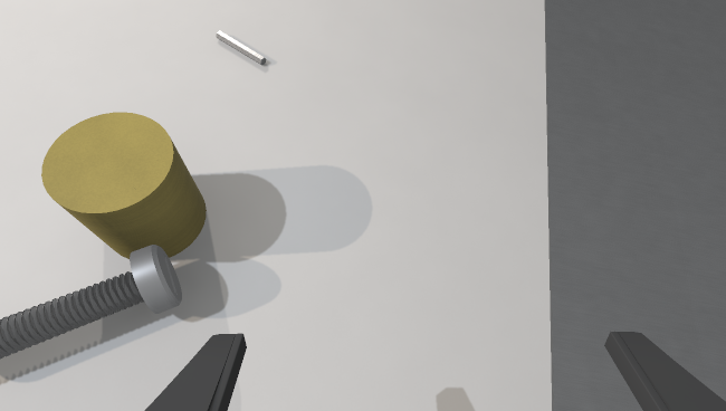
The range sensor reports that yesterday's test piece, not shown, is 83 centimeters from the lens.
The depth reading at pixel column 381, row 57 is 29.2 centimeters.
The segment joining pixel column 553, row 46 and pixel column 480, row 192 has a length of 159.4 centimeters.
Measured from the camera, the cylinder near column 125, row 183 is 17.3 centimeters away.
